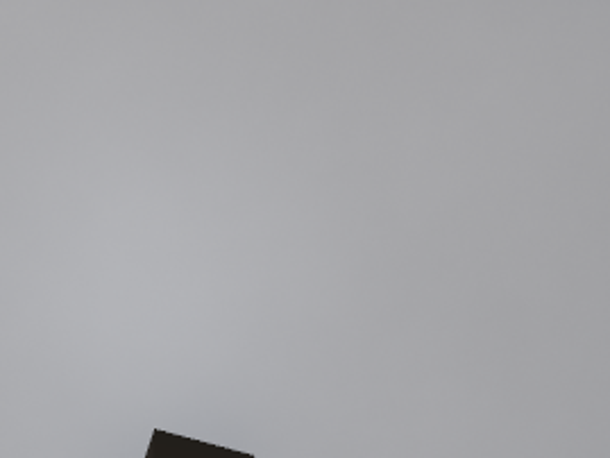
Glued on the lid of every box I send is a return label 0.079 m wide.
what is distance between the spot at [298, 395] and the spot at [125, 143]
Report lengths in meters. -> ~0.067 m.
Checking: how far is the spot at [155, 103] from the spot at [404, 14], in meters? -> ~0.051 m.
